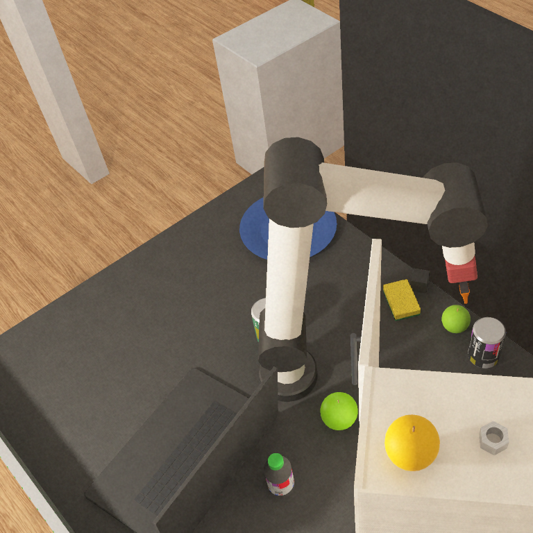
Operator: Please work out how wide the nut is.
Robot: It measures about 34 millimetres.
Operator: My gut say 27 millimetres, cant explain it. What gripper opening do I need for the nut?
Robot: 34 millimetres or so.
